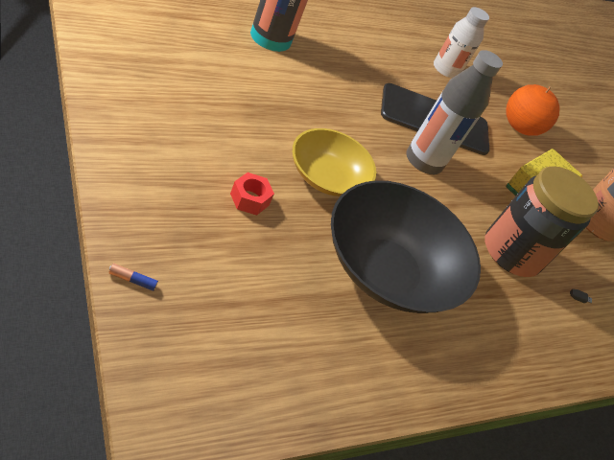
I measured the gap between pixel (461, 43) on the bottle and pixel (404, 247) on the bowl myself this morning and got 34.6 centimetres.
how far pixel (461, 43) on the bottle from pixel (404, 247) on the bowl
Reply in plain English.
The segment joining pixel (461, 43) on the bottle and pixel (404, 247) on the bowl has a length of 34.6 centimetres.
